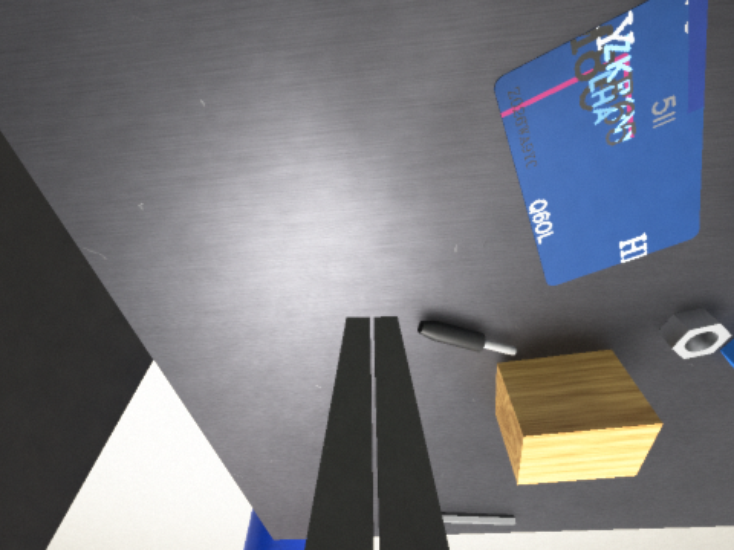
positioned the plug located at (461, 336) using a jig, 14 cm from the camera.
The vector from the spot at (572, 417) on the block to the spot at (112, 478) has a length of 229 cm.
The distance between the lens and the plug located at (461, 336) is 14 cm.
